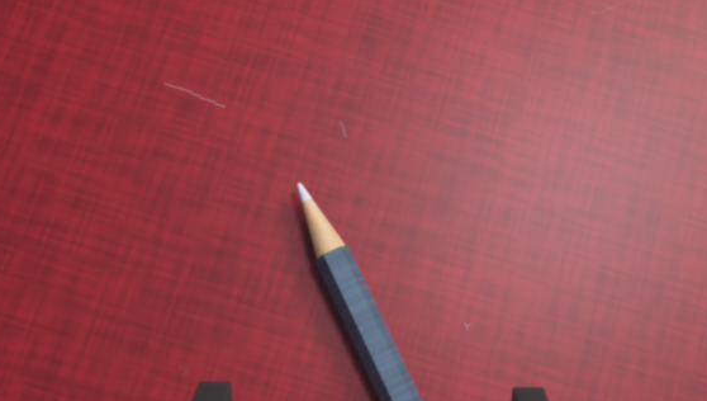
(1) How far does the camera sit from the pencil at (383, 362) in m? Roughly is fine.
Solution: ~0.21 meters
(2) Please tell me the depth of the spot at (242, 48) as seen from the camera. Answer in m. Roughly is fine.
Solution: ~0.23 meters
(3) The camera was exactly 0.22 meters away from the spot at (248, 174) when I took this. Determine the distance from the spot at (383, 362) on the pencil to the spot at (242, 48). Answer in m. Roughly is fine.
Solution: ~0.08 meters
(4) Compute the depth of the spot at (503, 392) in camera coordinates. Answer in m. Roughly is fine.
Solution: ~0.21 meters
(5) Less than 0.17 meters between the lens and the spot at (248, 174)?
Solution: no
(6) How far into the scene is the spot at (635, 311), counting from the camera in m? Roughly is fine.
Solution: ~0.21 meters
